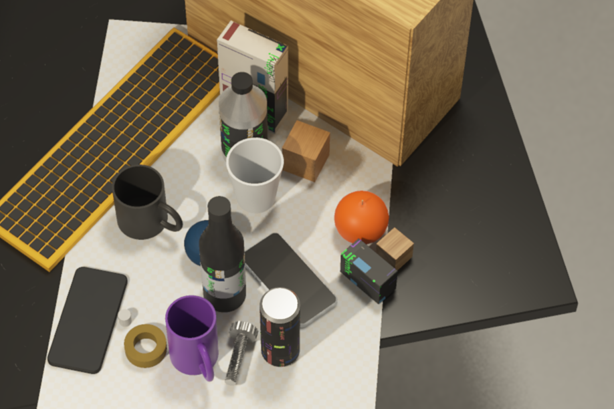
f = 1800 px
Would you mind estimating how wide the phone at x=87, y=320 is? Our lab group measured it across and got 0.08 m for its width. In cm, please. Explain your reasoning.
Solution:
Actual size ≈ 8.0 cm (as stated)
So the width is 8.0 cm.
